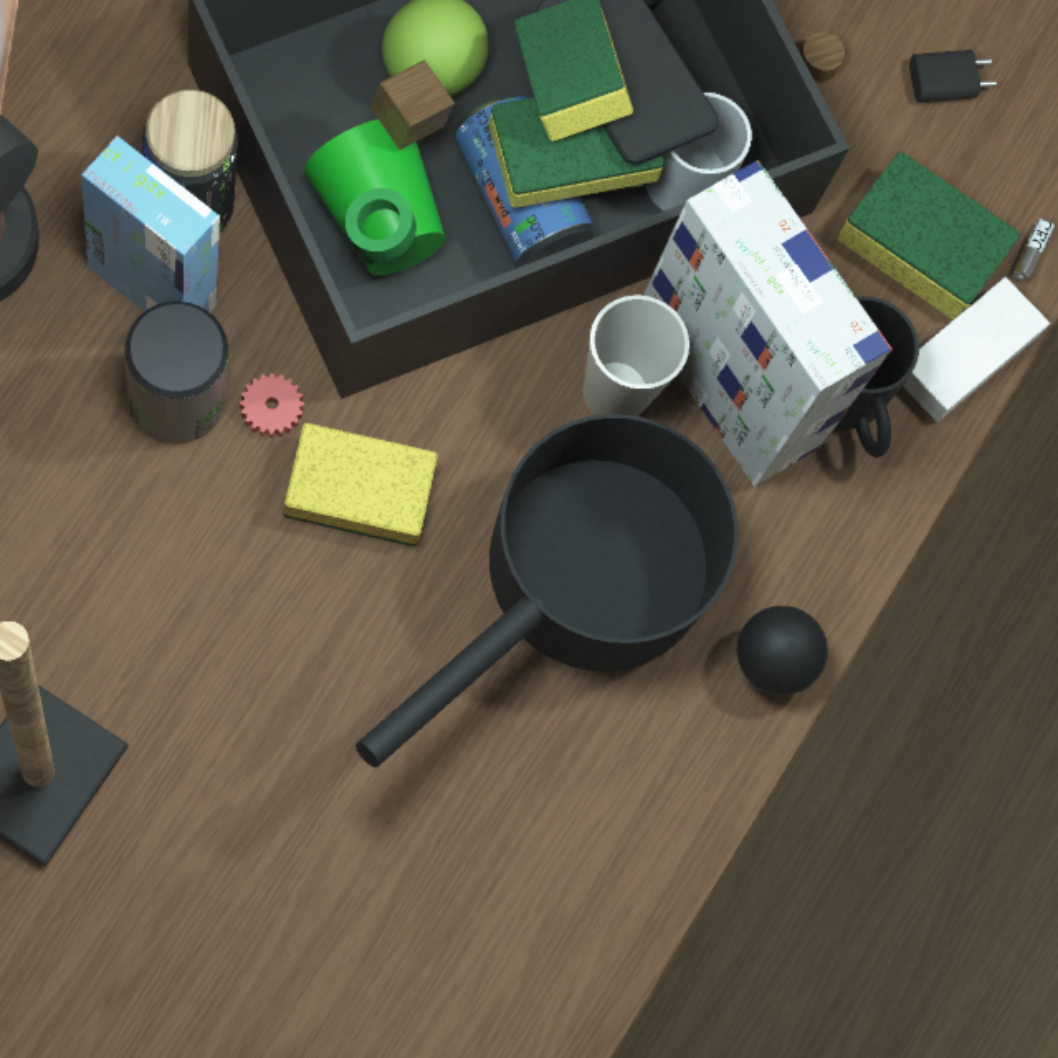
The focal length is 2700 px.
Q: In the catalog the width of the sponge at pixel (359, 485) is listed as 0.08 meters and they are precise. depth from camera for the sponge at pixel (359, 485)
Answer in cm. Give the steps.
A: True span ≈ 8.0 cm (your figure)
Endpoints: (349, 532), (370, 438)
Apparent span = sqrt((370 - 349)^2 + (532 - 438)^2) = 96 px
Depth = focal length * true span / apparent span = 2700 * 8.0 / 96 = 225.0 cm
